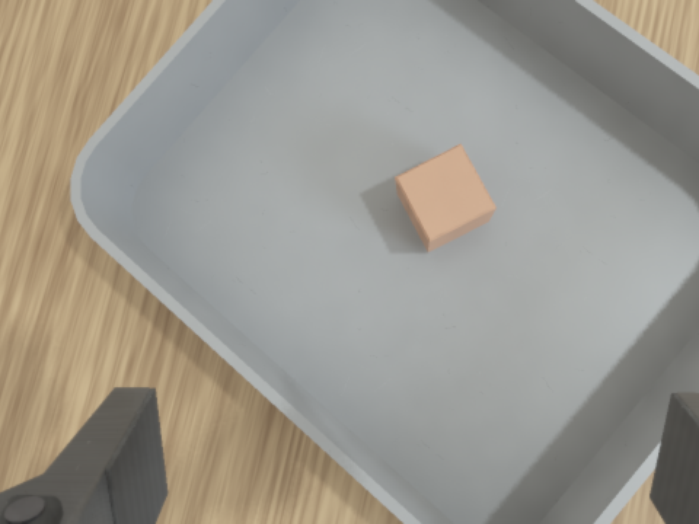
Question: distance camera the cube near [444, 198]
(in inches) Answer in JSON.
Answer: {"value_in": 11.3}

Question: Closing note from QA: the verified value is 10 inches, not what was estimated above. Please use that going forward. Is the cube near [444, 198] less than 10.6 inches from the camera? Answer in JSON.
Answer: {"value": true}

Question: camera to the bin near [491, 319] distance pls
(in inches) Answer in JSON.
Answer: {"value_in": 10.8}

